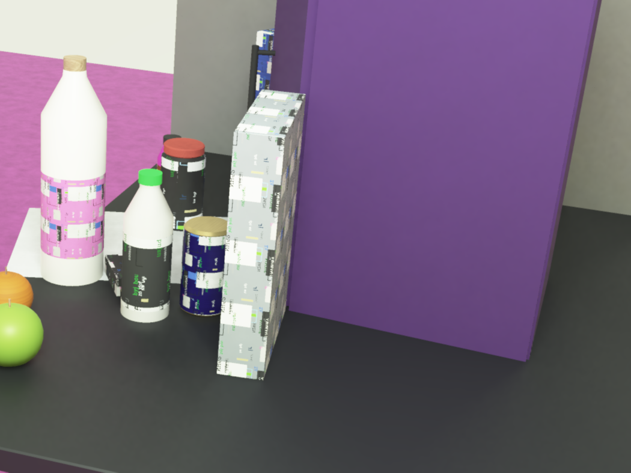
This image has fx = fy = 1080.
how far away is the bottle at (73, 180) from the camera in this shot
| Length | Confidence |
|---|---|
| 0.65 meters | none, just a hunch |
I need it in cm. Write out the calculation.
True size ~ 31.7 cm
Edge pixels: (73, 54), (73, 285)
Apparent size = 285 - 54 = 231 px
Distance = focal length * true size / apparent size = 1080 * 31.7 / 231 = 148.2 cm
